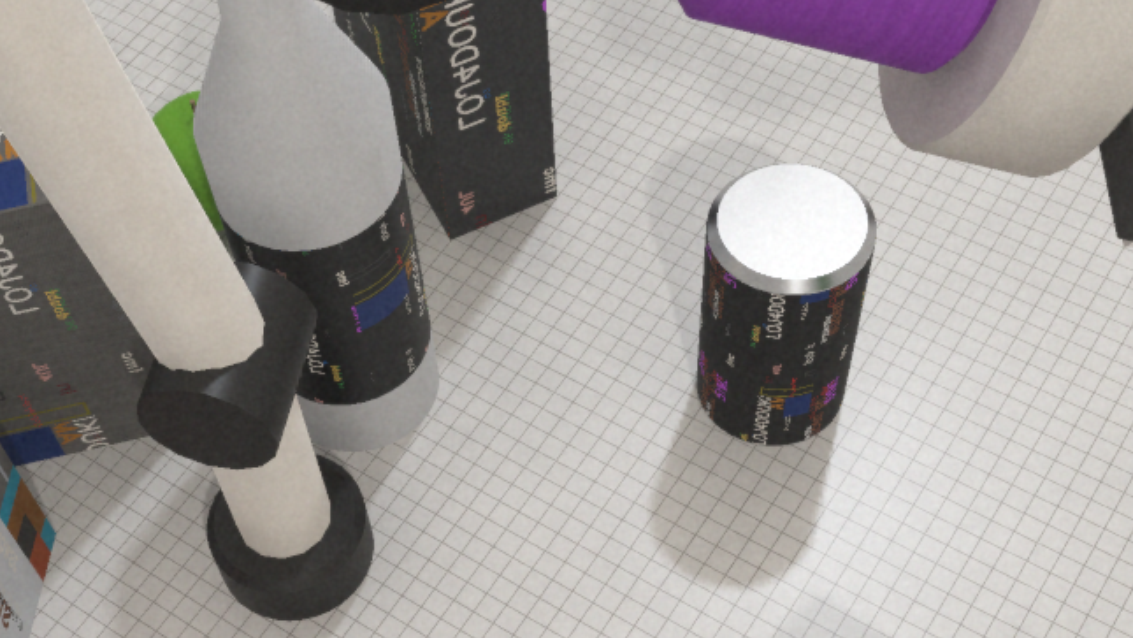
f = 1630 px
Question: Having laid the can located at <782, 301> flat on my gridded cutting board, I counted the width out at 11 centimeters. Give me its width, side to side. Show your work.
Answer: True size = 11.0 cm, as given
There's nothing to calculate: the width is 11.0 cm.
